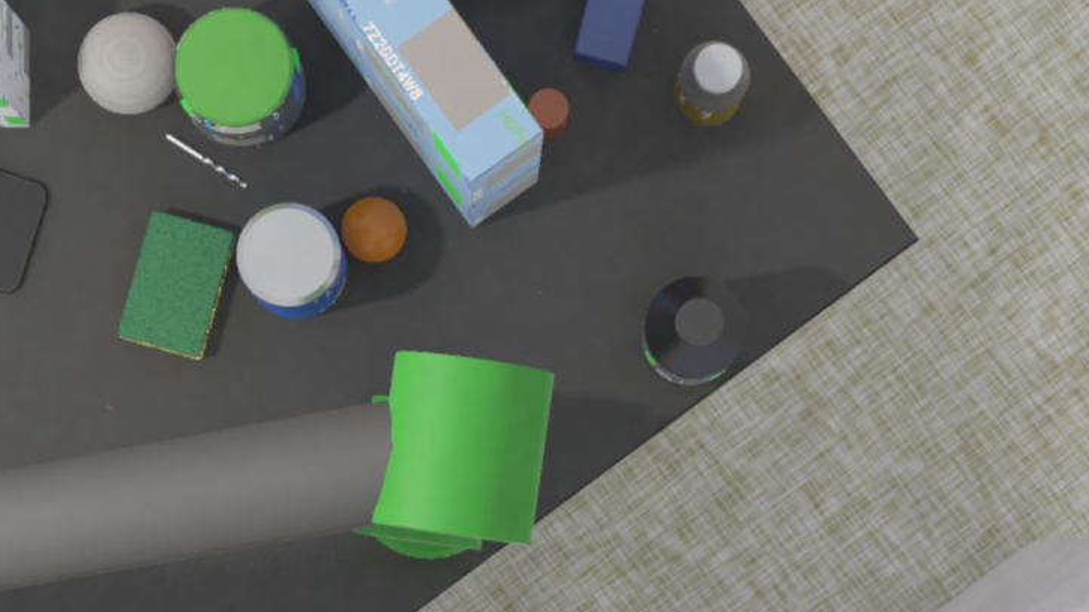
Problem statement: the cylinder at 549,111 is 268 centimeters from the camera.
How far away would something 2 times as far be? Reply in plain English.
That would be 536 centimeters.
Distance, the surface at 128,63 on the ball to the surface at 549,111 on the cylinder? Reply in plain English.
29 centimeters
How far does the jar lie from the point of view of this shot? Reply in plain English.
The depth is 262 centimeters.
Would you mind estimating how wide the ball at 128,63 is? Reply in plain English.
6 centimeters
